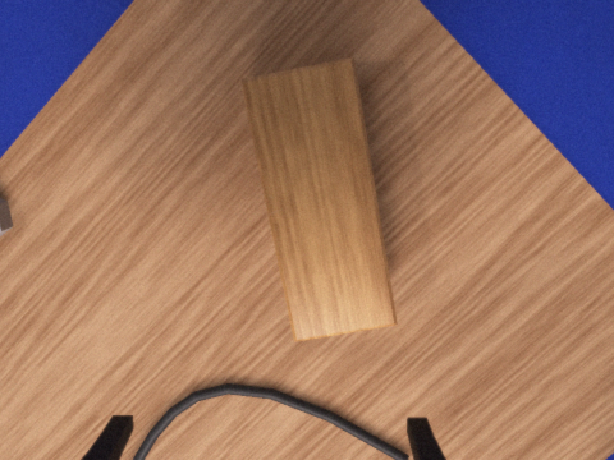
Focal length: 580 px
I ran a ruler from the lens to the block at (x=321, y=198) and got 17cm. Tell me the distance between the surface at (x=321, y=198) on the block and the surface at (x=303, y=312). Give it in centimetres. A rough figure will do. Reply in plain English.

Measured in 3D, the distance from the surface at (x=321, y=198) on the block to the surface at (x=303, y=312) is 4cm.

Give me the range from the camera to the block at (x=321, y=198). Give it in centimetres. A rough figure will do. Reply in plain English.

The distance from the camera to the block at (x=321, y=198) is 17cm.

